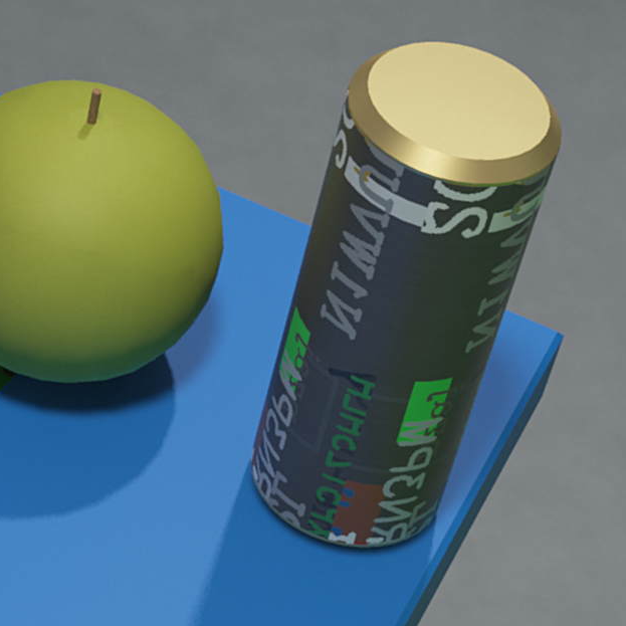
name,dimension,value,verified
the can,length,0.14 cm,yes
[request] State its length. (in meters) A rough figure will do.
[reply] It looks closer to 0.14 m, so I'd double-check that 0.14 cm.
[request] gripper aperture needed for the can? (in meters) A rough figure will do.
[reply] about 0.05 m
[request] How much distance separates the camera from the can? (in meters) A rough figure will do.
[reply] about 0.68 m
